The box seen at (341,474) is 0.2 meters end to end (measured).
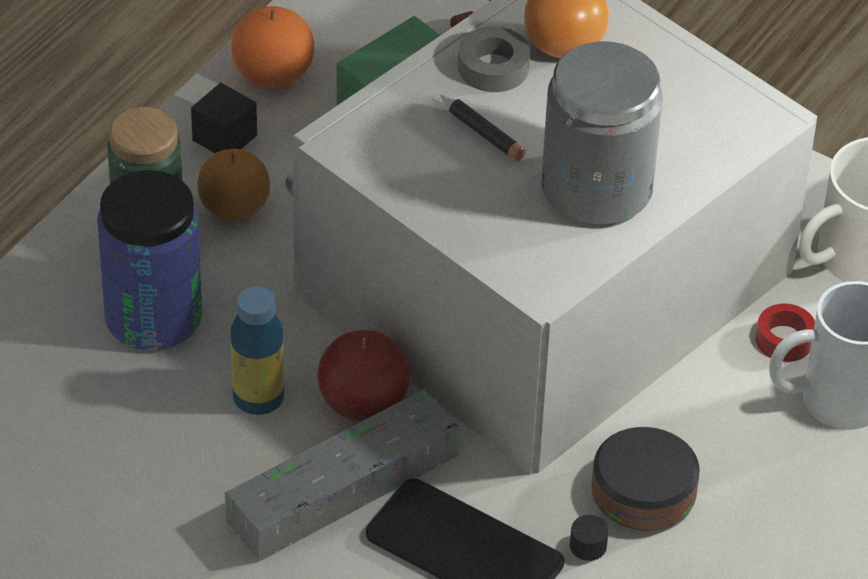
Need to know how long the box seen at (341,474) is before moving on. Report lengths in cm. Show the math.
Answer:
Real span ~ 20.0 cm (your figure)
There's nothing to calculate: the length is 20.0 cm.
